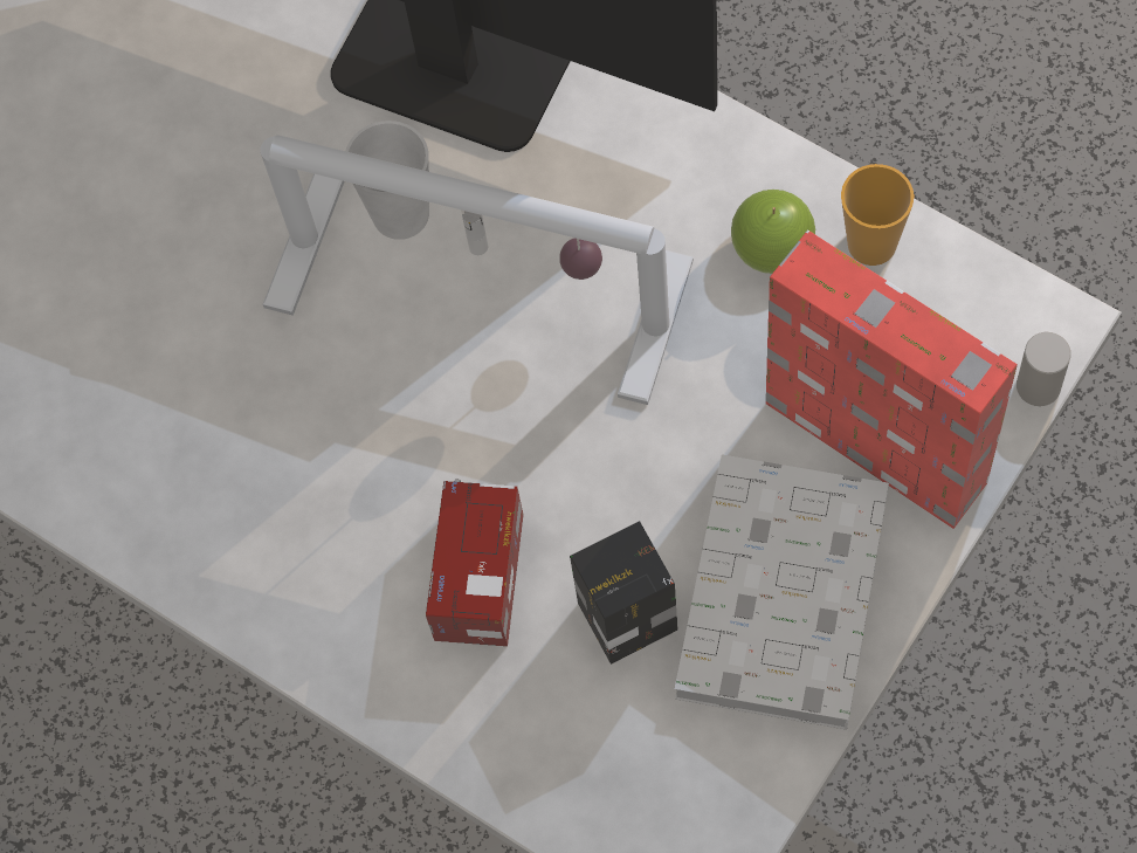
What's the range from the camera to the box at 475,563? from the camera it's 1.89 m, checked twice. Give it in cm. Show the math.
Depth = 189.0 cm (your figure)
There's nothing to calculate: the depth is 189.0 cm.
